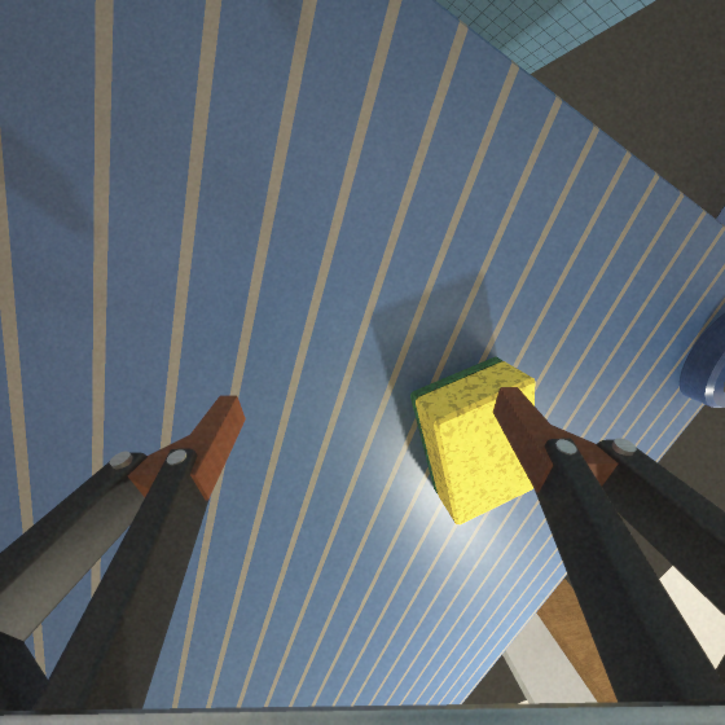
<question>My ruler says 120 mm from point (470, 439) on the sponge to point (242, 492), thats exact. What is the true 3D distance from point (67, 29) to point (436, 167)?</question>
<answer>113 mm</answer>
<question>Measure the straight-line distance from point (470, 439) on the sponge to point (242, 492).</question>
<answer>120 mm</answer>
